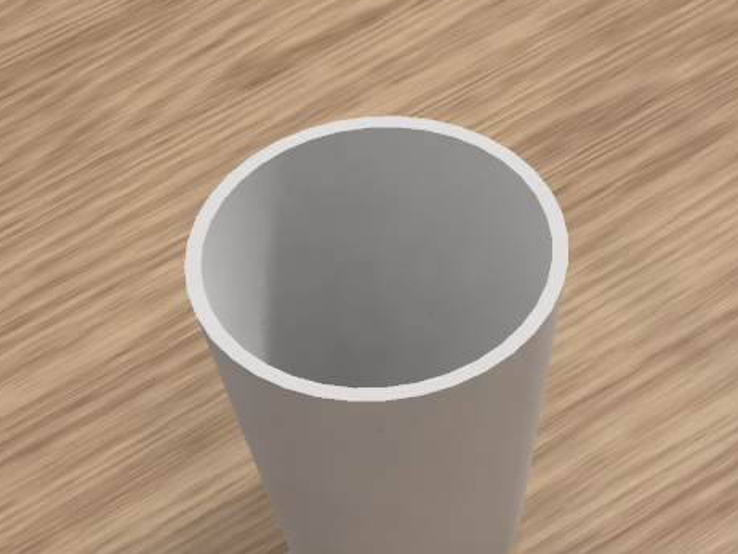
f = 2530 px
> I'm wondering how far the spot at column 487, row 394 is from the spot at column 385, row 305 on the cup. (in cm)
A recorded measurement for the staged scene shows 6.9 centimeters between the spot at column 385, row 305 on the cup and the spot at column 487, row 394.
6.9 centimeters
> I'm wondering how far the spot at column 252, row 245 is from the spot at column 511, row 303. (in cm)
Straight line: 5.3 centimeters.
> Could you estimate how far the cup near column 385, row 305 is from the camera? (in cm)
52 centimeters.
